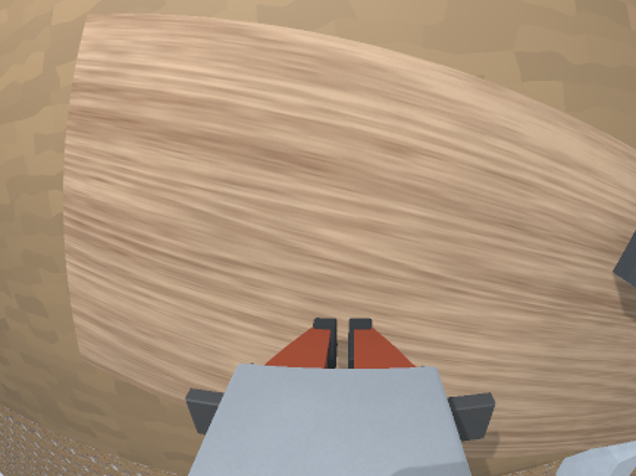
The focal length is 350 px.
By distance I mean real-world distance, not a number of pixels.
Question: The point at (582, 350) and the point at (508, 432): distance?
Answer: about 2.9 inches

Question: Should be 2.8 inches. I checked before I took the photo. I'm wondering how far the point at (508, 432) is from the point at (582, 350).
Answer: 2.8 inches

